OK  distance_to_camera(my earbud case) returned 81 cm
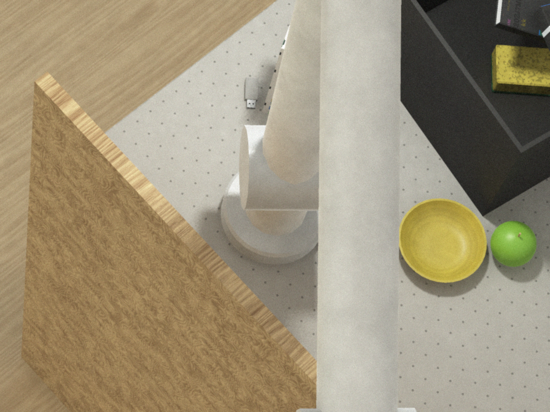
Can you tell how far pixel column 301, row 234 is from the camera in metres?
2.72 m
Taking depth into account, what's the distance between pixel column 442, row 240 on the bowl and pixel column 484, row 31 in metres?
0.33 m
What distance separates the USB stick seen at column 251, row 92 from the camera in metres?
2.81 m
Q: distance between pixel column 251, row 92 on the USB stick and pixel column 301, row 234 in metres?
0.23 m
